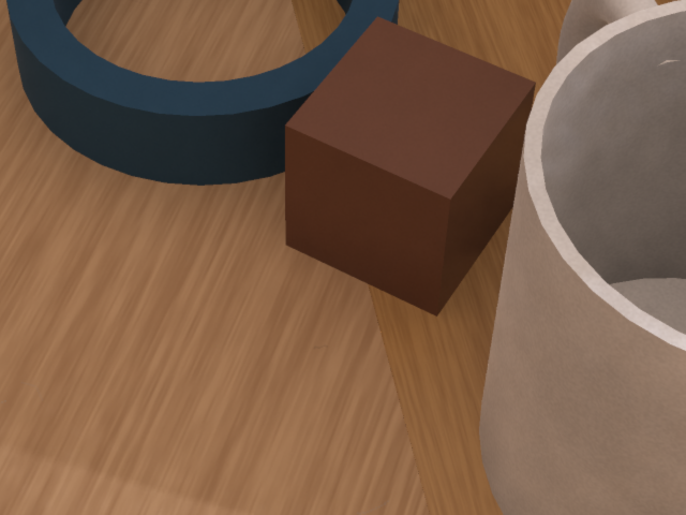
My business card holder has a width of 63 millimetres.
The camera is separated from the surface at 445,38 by 430 millimetres.
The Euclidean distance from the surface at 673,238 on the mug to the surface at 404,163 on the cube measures 65 millimetres.
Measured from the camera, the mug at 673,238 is 365 millimetres away.
